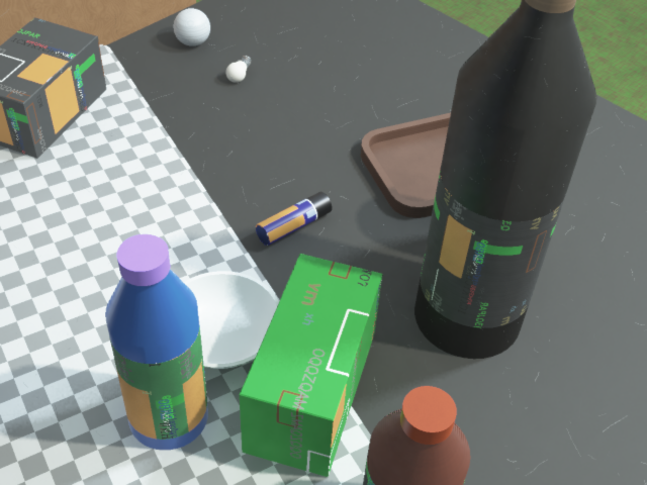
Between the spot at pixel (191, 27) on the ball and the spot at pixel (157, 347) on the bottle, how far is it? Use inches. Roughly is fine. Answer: Straight line: 20 inches.
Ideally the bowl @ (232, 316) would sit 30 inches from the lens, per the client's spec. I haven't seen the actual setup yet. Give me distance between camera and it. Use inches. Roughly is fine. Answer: Looks like 28 inches.
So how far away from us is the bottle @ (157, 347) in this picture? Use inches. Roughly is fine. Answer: The bottle @ (157, 347) sits about 21 inches away.
